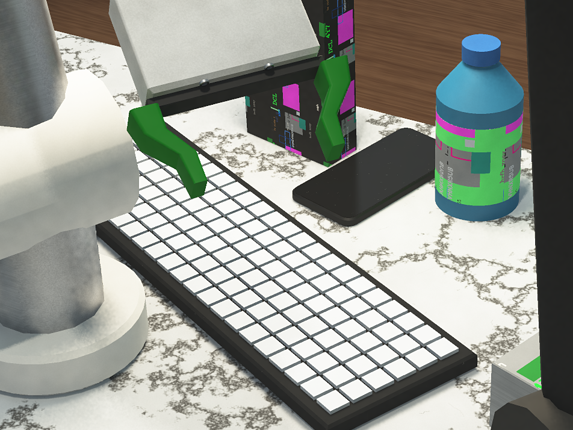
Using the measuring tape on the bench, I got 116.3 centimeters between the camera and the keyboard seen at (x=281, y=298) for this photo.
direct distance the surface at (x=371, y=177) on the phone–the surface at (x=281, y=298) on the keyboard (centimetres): 19.2
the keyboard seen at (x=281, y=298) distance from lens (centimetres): 116.3
